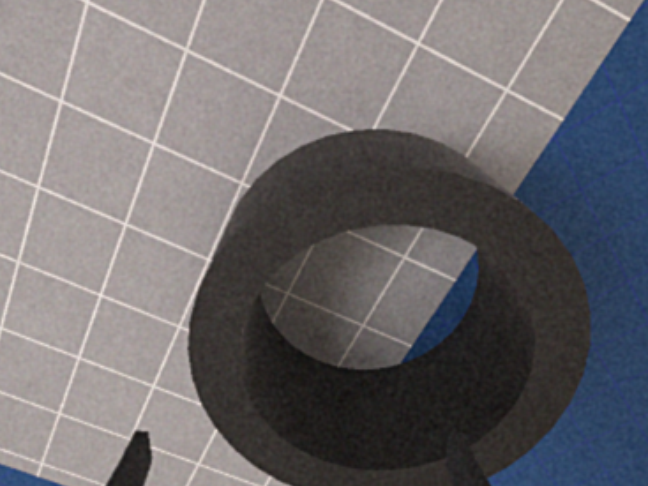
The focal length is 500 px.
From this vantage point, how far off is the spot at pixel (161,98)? Its depth is about 15 cm.
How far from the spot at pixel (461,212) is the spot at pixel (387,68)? roughly 6 cm
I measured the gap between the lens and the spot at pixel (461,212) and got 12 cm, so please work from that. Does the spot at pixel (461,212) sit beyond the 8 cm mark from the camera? Yes.
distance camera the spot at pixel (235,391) The camera is 14 cm from the spot at pixel (235,391).
